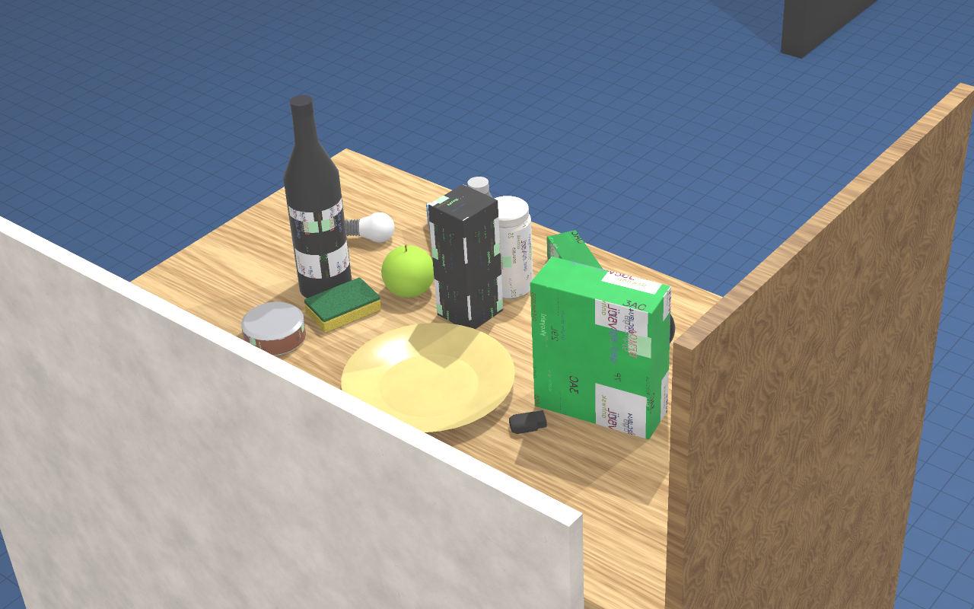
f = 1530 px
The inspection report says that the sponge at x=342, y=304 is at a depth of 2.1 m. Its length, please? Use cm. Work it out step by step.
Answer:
Depth ≈ 210.0 cm (from the question)
Endpoints: (310, 317), (373, 291)
Size in pixels = √((373 − 310)² + (317 − 291)²) = 68 px
Actual size = depth × size in pixels / focal length = 210.0 × 68 / 1530 = 9.3 cm
